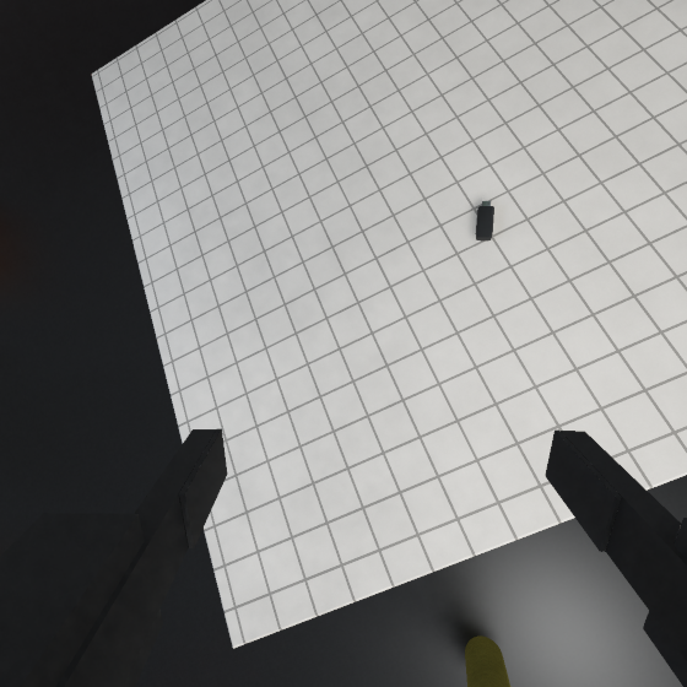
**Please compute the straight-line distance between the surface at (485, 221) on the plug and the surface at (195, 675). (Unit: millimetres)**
approximately 1420 mm

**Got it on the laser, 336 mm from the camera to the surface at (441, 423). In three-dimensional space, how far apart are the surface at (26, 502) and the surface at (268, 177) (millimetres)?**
approximately 1628 mm

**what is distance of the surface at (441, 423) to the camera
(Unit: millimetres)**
336 mm

